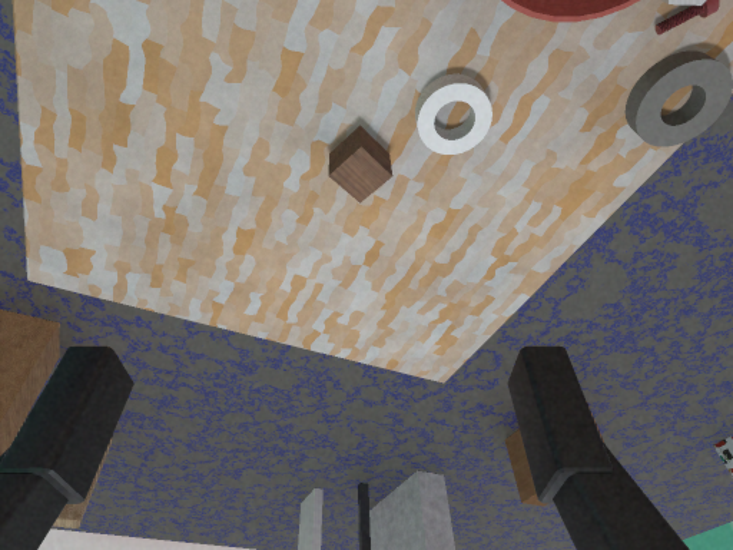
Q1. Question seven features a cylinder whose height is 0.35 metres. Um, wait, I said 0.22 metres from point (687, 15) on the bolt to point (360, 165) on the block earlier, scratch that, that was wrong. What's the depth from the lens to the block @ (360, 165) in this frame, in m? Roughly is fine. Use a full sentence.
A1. Relative to the camera, the block @ (360, 165) sits at a depth of 0.36 metres.

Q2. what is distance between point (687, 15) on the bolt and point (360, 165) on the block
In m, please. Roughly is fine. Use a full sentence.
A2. Point (687, 15) on the bolt and point (360, 165) on the block are 0.25 metres apart.

